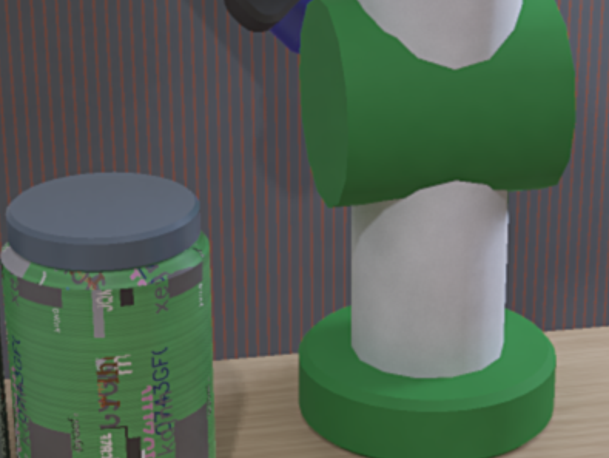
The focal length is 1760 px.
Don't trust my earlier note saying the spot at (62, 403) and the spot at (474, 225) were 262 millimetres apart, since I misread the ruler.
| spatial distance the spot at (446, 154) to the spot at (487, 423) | 130 millimetres |
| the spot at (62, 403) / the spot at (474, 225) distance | 209 millimetres |
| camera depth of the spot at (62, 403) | 717 millimetres |
